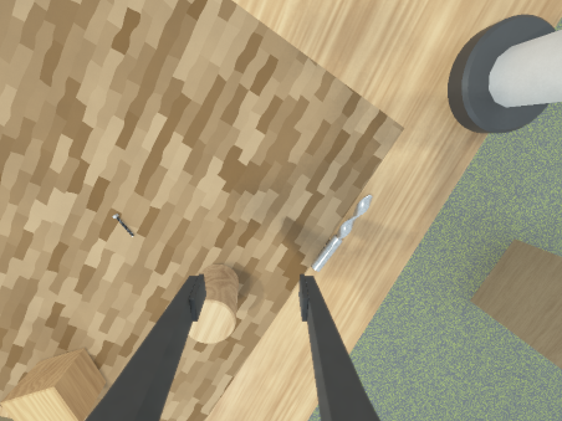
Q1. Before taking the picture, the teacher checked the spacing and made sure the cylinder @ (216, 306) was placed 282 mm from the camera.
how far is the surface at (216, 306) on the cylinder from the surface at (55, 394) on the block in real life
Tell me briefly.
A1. I get 236 mm.

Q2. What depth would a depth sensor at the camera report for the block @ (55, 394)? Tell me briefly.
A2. That's 313 mm.

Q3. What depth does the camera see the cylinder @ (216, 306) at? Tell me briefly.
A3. From what you told me, 282 mm.

